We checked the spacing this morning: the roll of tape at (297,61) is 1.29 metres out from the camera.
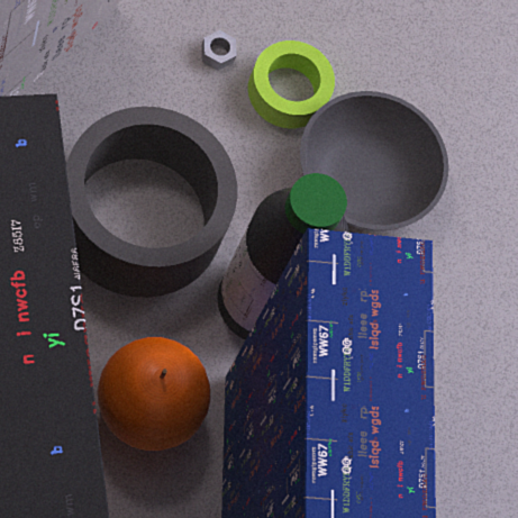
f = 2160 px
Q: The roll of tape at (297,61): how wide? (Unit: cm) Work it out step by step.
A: Depth ≈ 129.0 cm, as given
Edges: (260, 115), (319, 50)
Size in the image = √((319 − 260)² + (115 − 50)²) = 88 px
Real size = depth × size in the image / focal length = 129.0 × 88 / 2160 = 5.3 cm
